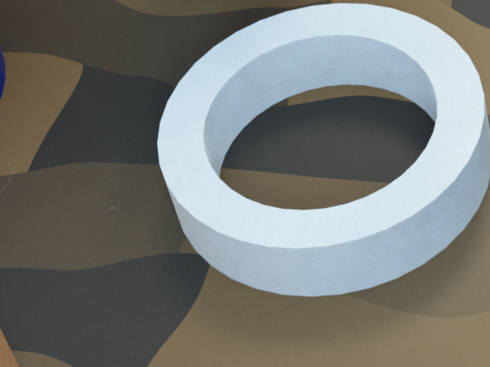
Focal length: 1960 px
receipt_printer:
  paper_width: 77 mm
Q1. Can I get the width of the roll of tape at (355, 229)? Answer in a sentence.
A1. Width-wise, the roll of tape at (355, 229) comes in at 104 mm.

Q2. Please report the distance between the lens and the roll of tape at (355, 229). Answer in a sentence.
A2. The roll of tape at (355, 229) sits 595 mm from the camera.

